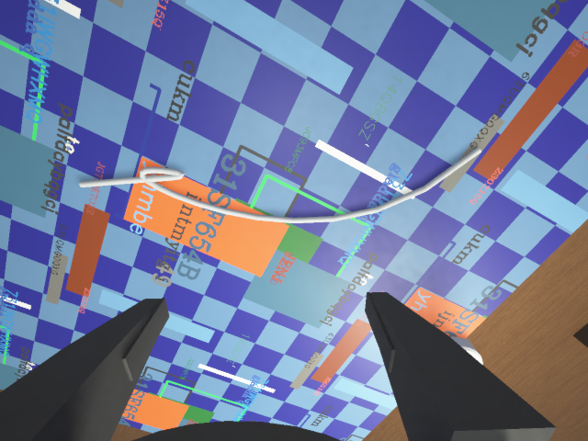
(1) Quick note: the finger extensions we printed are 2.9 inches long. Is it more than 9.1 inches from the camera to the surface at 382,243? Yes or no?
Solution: Yes.
